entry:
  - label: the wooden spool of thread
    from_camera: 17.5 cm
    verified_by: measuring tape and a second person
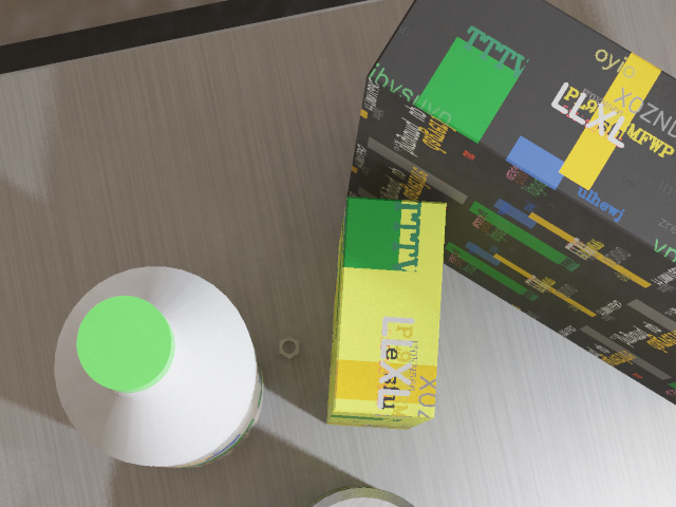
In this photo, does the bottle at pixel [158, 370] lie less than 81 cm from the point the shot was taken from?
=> Yes
